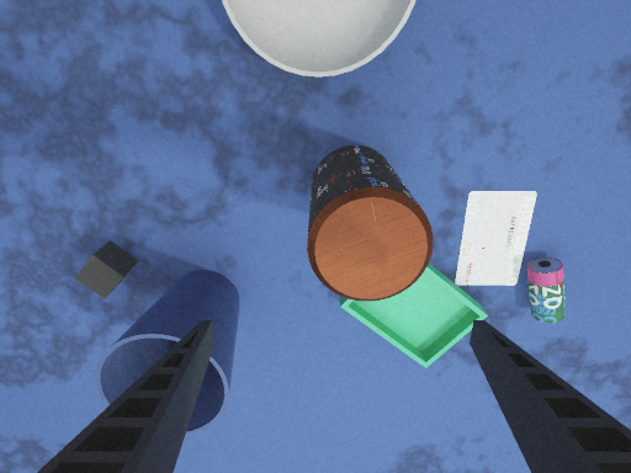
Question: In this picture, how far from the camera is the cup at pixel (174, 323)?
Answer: 25.9 centimetres

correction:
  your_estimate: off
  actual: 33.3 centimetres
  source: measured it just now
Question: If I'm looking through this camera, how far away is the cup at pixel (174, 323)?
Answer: 33.3 centimetres

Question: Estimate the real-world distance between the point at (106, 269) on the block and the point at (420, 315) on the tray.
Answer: 34.6 centimetres

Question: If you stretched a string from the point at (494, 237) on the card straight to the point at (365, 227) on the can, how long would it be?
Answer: 23.3 centimetres

